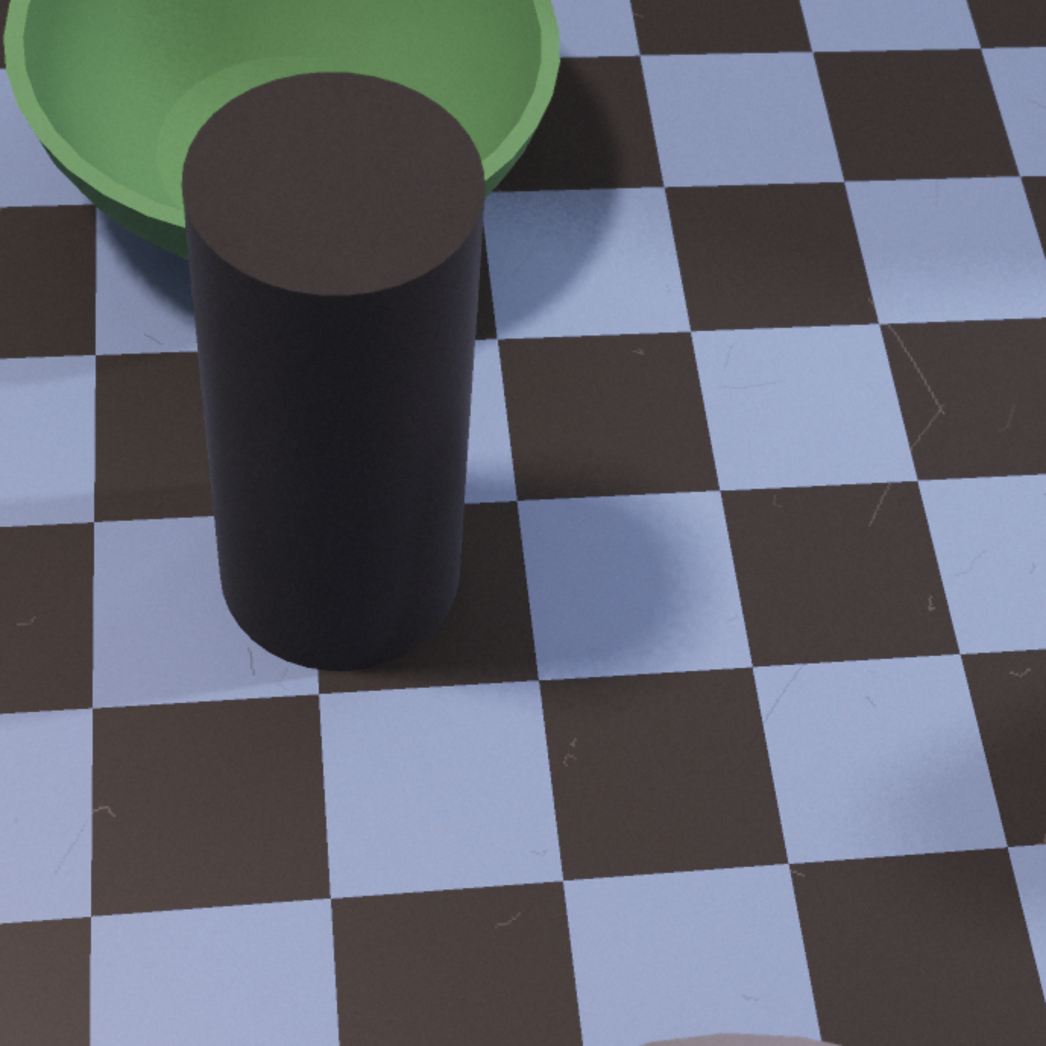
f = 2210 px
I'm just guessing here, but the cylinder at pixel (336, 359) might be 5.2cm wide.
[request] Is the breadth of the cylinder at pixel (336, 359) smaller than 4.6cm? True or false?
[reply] true
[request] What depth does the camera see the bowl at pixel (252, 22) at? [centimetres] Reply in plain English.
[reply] Somewhere near 39.1cm.
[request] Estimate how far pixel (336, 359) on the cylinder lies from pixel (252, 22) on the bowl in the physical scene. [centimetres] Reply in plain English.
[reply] About 14.5cm apart.
